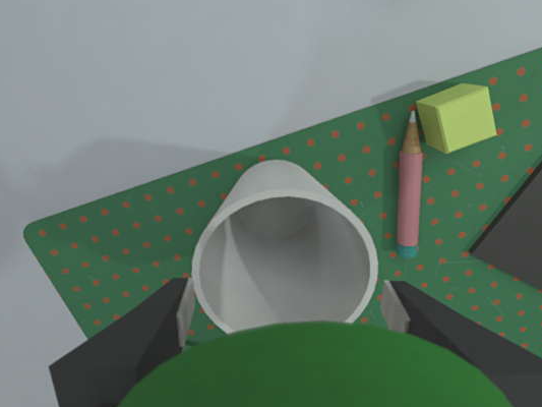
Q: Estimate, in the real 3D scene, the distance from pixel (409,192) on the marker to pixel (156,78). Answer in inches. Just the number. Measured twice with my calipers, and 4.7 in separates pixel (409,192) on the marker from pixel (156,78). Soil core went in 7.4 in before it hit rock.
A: 4.7
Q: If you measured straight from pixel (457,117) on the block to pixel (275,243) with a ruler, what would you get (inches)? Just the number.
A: 3.6
